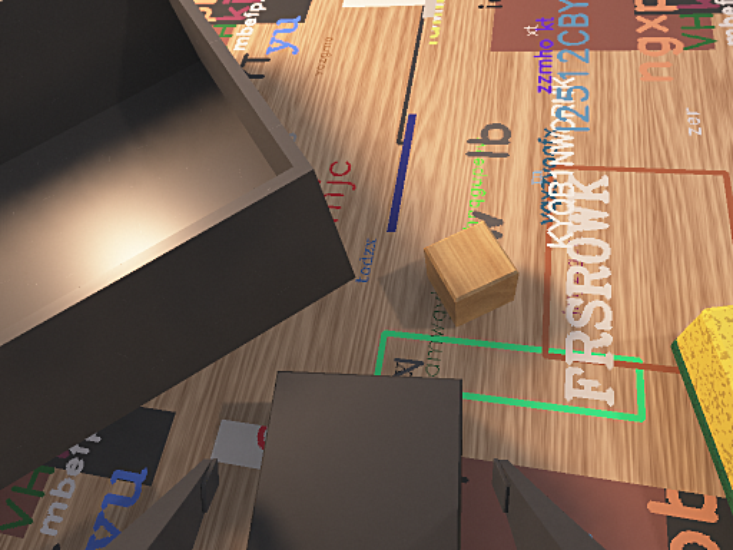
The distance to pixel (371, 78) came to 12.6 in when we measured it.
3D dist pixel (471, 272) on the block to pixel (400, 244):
2.1 in
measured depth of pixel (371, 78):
12.6 in
